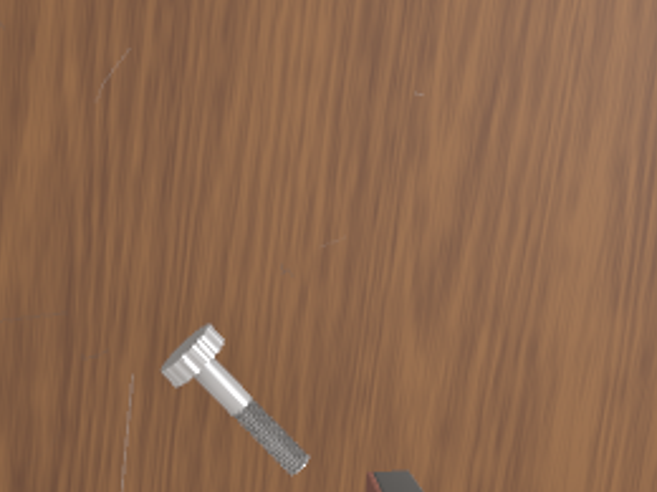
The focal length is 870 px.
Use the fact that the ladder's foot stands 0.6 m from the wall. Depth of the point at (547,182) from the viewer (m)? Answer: 0.196 m
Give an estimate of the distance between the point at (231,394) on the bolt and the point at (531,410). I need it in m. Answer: 0.068 m
